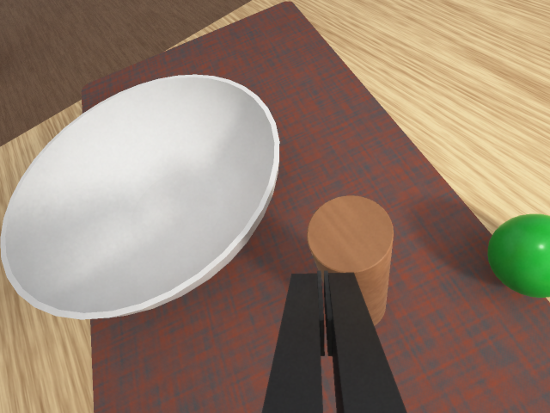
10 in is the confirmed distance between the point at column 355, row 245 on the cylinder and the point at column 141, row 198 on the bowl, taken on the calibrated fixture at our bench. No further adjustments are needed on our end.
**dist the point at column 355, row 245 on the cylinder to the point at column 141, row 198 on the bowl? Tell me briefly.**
Using the given value, 10 in.

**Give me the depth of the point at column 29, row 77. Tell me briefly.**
97.2 in.

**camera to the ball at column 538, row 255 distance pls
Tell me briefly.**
The camera is 6.8 in from the ball at column 538, row 255.

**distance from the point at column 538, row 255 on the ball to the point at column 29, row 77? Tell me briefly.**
Straight line: 121.2 in.

